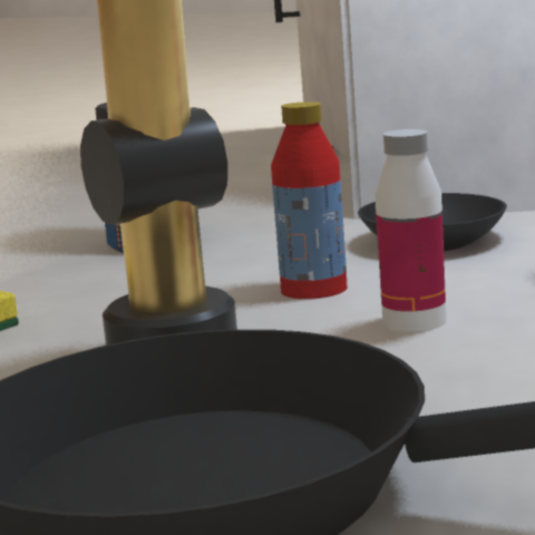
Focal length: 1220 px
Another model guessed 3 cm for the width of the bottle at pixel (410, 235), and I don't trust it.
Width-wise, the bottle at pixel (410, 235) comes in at 4 cm.
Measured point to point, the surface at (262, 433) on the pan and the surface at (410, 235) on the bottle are 21 cm apart.
